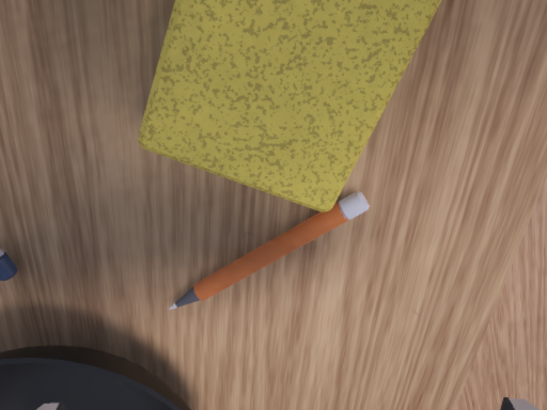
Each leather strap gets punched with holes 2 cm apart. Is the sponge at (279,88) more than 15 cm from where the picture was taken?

No

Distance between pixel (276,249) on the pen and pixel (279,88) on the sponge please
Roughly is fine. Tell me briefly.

roughly 8 cm

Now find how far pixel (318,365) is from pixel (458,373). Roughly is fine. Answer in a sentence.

My estimate is 7 cm.

